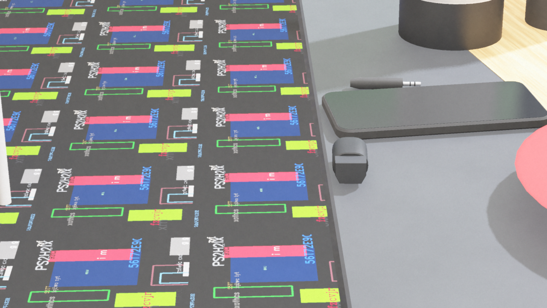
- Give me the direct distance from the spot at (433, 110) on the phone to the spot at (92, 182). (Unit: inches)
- I get 79.8 in.
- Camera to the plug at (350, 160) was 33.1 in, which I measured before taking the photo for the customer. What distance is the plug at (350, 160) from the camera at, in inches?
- The camera is 33.1 in from the plug at (350, 160).
